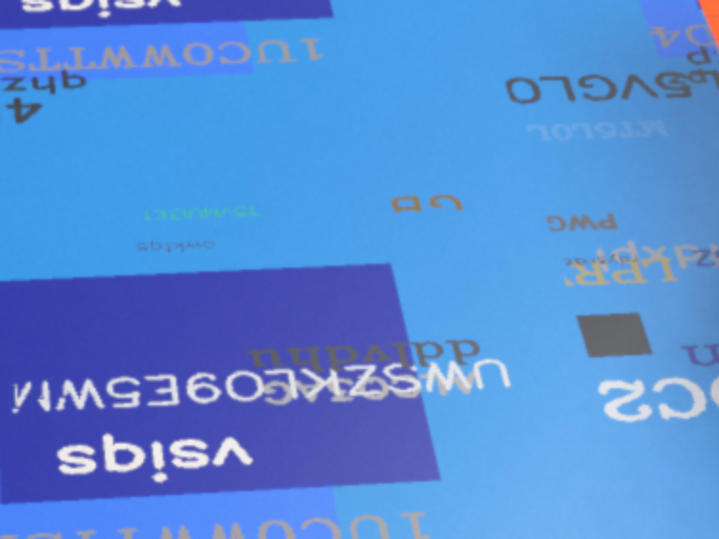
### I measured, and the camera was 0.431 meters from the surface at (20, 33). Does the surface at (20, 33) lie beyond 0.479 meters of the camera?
no

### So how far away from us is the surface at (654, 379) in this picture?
0.372 meters

